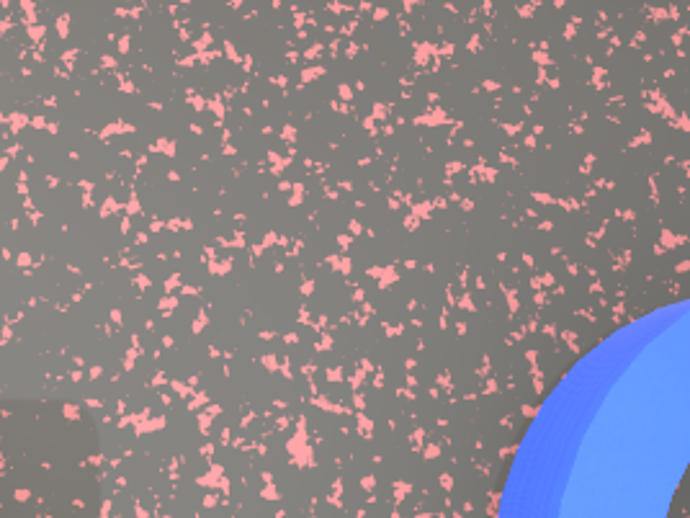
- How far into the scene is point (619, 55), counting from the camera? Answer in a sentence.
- It's roughly 21 centimetres from the lens.
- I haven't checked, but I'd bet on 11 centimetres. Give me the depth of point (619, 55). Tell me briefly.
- Estimated at 21 centimetres.
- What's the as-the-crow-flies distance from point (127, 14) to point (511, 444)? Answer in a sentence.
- It's about 10 centimetres.
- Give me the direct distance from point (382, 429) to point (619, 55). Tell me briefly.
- Somewhere around 9 centimetres.
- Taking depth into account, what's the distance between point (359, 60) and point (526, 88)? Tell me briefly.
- About 3 centimetres apart.
